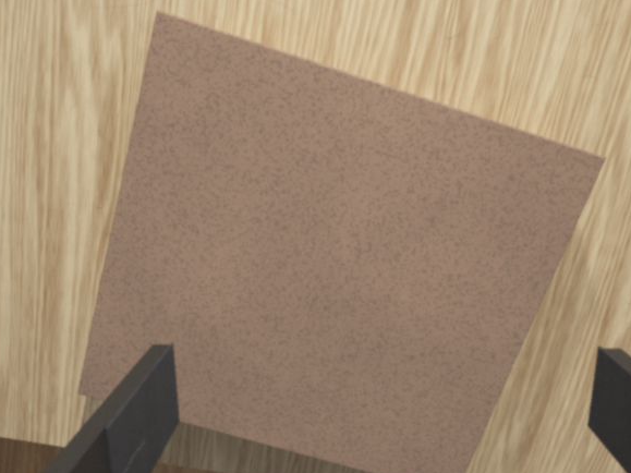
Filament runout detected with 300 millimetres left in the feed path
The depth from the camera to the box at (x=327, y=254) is 200 millimetres.
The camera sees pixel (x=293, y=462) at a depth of 272 millimetres.
